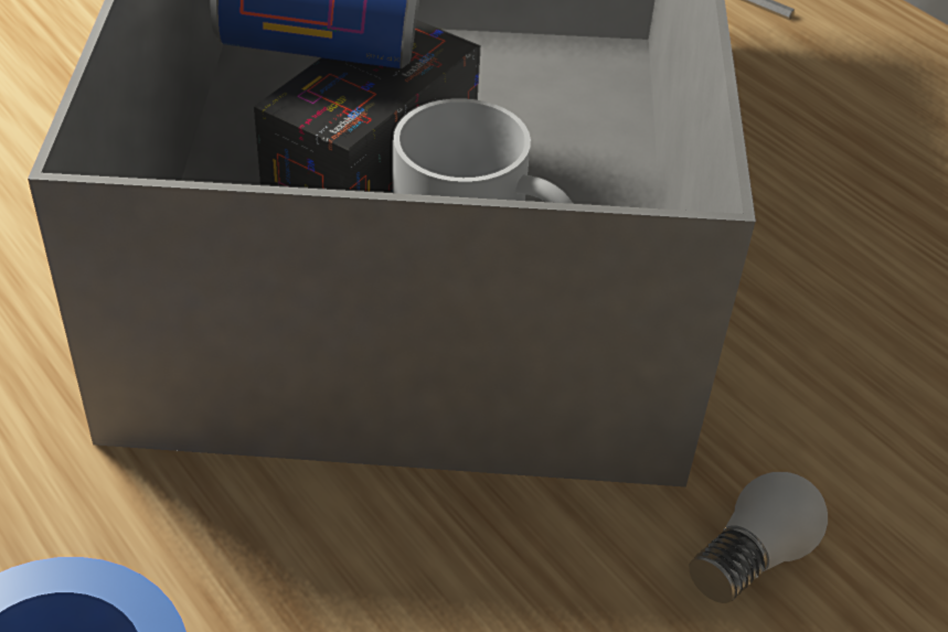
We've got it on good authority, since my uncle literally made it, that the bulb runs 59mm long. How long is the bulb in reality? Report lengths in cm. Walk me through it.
Physical size ≈ 5.9 cm (as stated)
No estimate is needed, so the answer is 5.9 cm.
